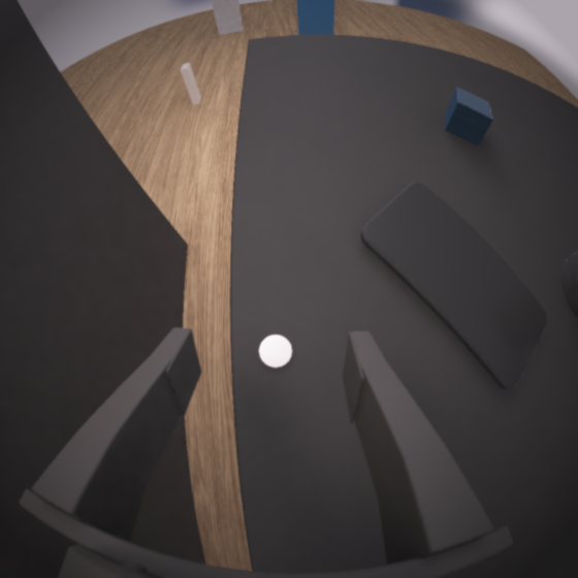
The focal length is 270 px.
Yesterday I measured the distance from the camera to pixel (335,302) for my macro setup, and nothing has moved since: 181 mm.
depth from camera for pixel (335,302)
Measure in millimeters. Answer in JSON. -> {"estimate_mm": 181}
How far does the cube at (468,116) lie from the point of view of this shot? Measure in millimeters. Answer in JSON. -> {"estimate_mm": 201}
